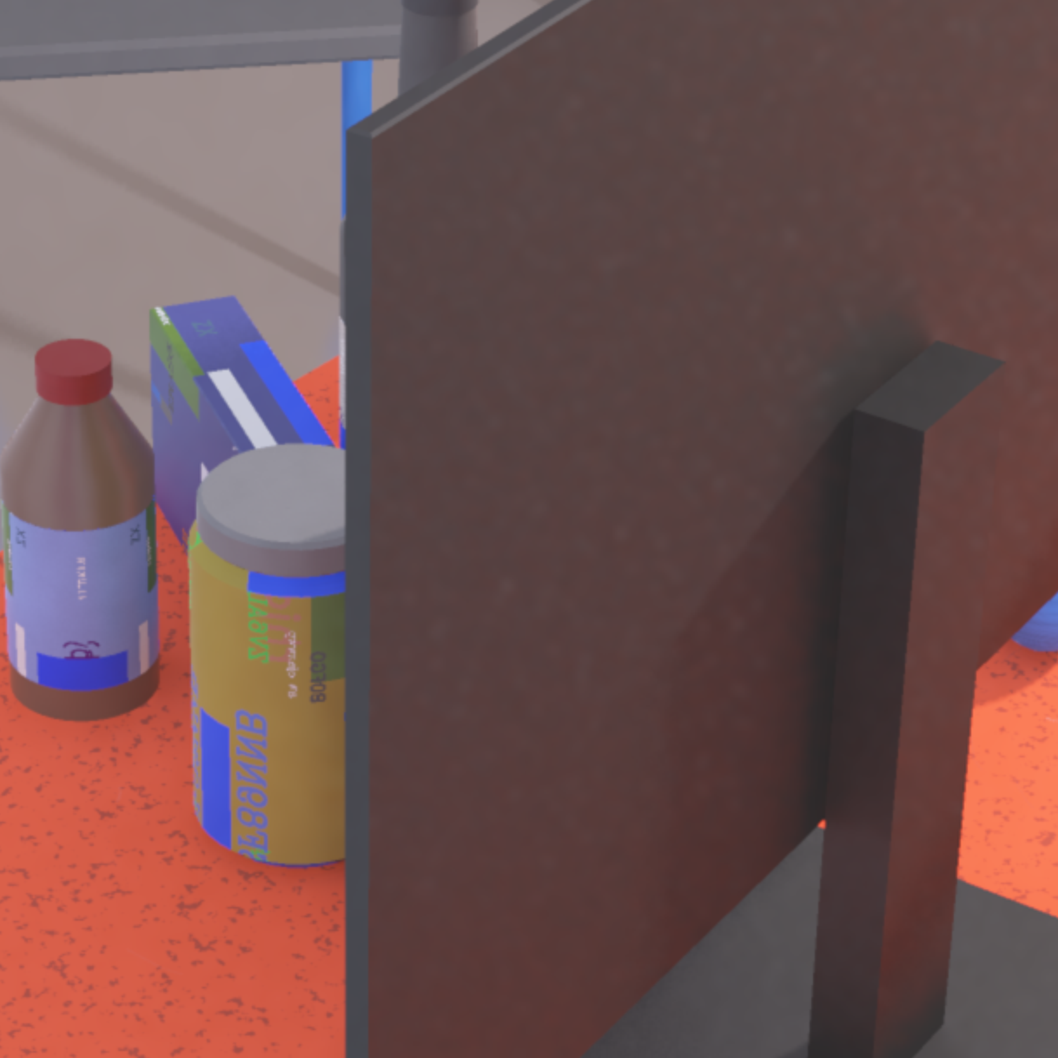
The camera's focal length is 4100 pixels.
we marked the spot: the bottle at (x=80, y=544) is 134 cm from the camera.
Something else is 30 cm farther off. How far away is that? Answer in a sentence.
That comes to 164 cm.
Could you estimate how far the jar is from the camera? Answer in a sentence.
The camera is 126 cm from the jar.
